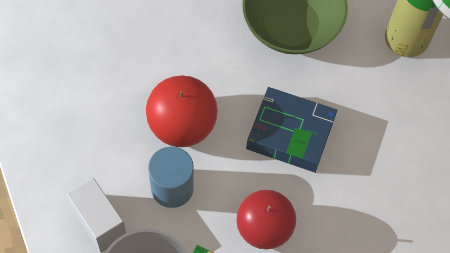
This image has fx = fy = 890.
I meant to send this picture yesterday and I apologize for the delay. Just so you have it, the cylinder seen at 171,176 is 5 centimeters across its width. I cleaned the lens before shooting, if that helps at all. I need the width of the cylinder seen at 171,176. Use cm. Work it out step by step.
Actual size ~ 5.0 cm (from the question)
So the width is 5.0 cm.
